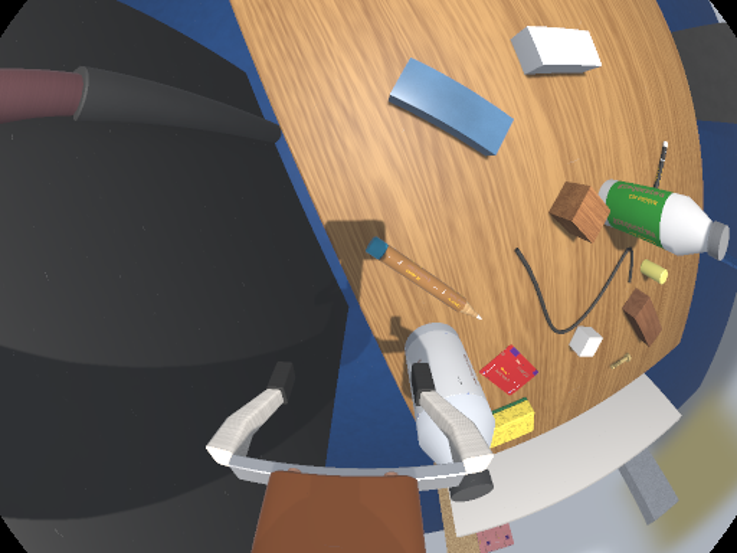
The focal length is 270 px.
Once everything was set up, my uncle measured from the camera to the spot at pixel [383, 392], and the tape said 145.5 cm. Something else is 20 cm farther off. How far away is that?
That comes to 165.5 cm.

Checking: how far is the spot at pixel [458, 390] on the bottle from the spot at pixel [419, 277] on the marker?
It comes to 10.6 cm.

